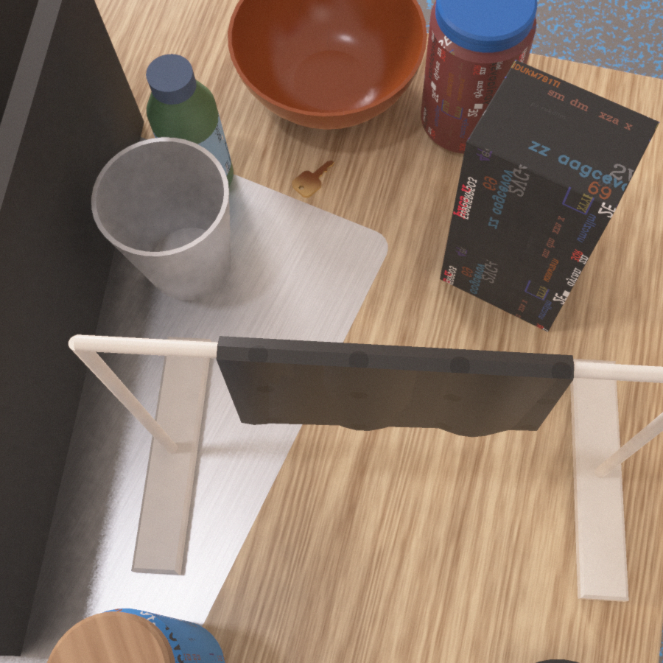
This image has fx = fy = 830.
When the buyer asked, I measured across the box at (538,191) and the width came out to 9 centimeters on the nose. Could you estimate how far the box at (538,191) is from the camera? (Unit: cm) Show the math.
True size ≈ 9.0 cm, as given
Endpoints: (463, 157), (605, 228)
Size in pixels = √((605 − 463)² + (228 − 157)²) = 159 px
Distance from the camera = focal length × true size / size in pixels = 830 × 9.0 / 159 = 47.0 cm
